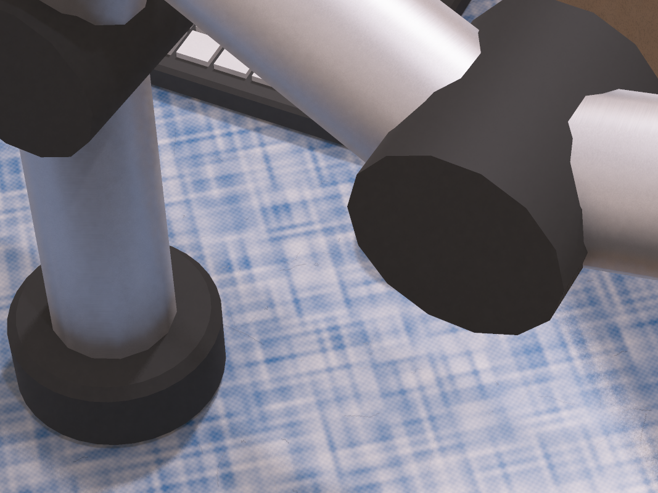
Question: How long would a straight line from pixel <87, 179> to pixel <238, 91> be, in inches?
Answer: Roughly 8.3in.

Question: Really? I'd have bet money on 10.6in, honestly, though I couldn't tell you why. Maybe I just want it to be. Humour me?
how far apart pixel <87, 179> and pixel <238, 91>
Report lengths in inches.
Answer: Estimated: 8.3in.

